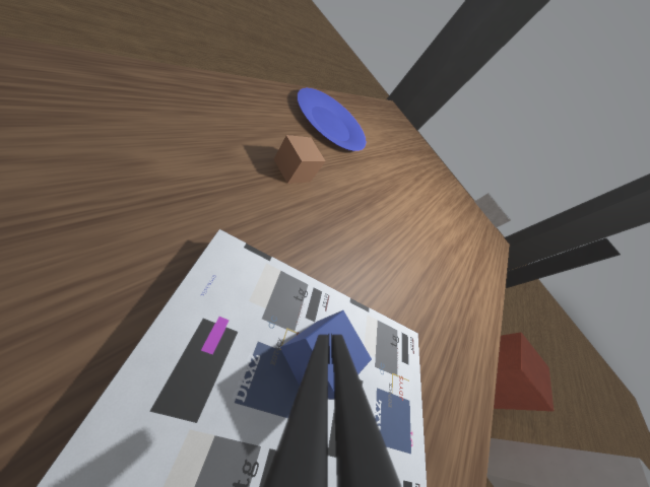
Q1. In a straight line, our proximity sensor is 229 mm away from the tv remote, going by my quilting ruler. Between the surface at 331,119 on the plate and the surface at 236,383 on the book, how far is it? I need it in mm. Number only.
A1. 464

